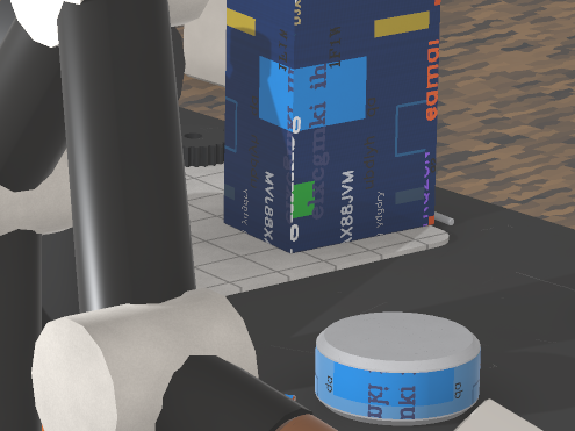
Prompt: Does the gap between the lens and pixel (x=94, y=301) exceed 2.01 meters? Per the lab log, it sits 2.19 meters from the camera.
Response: Yes.

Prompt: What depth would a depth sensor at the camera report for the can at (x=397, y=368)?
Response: The camera is 2.72 meters from the can at (x=397, y=368).

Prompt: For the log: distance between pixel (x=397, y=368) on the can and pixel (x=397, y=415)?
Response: 0.03 meters

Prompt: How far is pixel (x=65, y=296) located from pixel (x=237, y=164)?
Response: Straight line: 0.38 meters.

